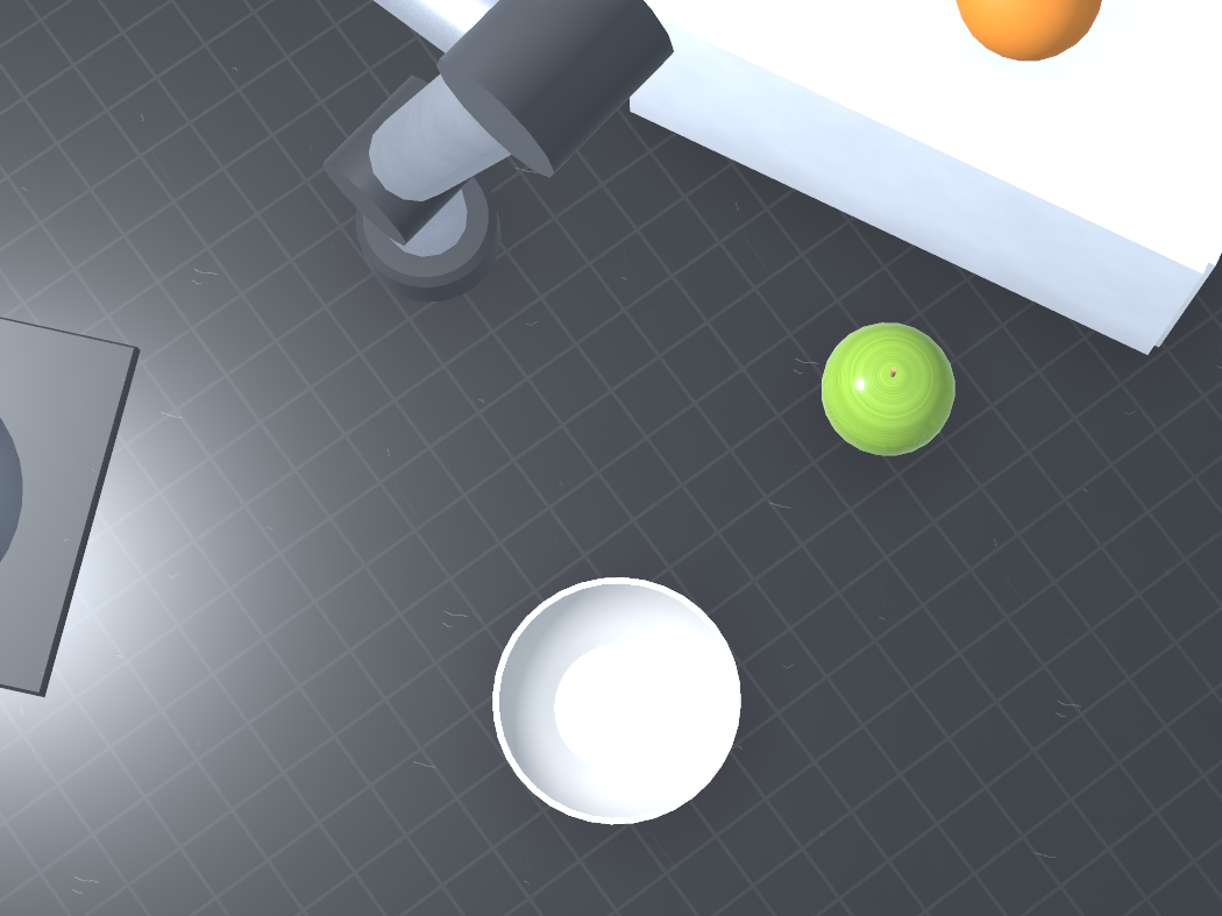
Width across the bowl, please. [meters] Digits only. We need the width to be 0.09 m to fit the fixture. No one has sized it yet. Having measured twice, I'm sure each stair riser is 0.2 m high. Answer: 0.12
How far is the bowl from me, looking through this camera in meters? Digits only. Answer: 1.33
